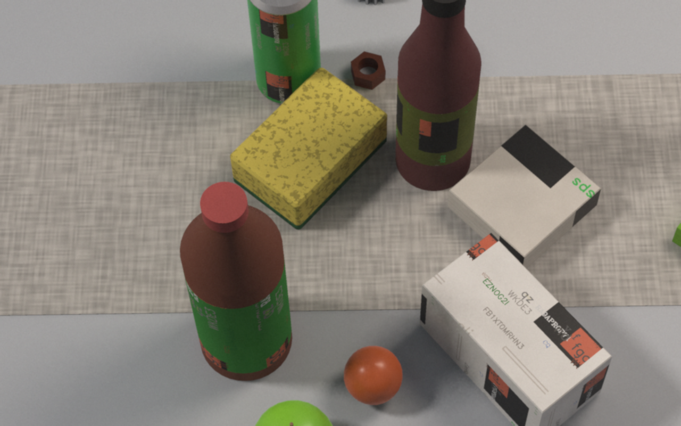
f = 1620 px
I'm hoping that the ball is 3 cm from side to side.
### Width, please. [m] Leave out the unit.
0.042

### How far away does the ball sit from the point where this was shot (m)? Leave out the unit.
1.159

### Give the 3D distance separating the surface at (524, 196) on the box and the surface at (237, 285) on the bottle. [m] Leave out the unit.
0.277

